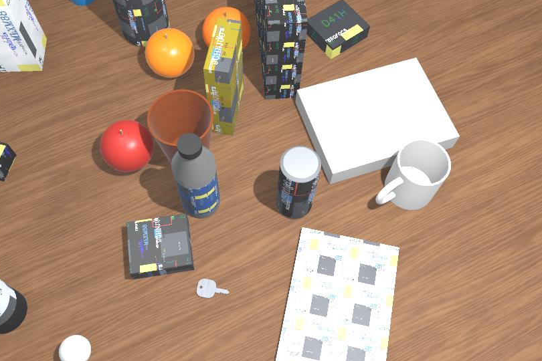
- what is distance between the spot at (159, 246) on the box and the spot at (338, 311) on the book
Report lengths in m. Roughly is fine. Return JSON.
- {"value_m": 0.26}
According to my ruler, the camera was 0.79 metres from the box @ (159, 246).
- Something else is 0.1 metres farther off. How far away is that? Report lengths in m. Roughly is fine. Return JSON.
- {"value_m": 0.89}
